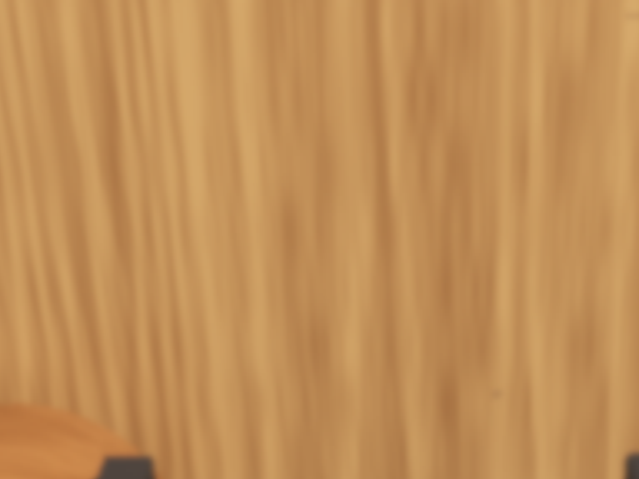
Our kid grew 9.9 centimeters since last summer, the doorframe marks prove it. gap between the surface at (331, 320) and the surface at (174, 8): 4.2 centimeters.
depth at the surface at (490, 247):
13.8 centimeters
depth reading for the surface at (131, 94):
13.3 centimeters
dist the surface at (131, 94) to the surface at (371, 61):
2.7 centimeters
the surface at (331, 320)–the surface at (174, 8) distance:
4.2 centimeters
